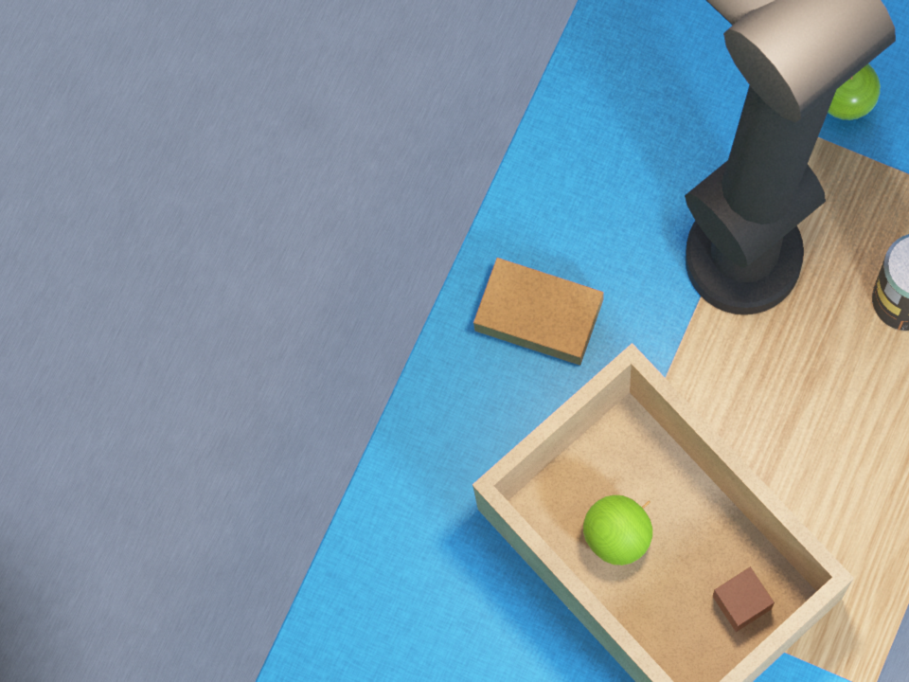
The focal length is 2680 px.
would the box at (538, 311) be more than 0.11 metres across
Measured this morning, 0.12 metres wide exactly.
yes
